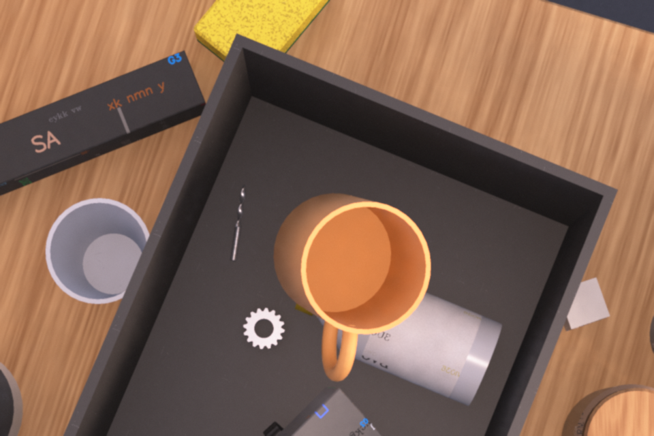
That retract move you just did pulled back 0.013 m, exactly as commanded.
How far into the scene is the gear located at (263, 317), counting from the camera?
1.32 m
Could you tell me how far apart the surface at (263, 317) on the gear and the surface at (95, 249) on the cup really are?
0.13 m
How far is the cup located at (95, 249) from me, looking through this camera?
1.34 m
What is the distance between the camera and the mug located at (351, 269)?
1.27 m
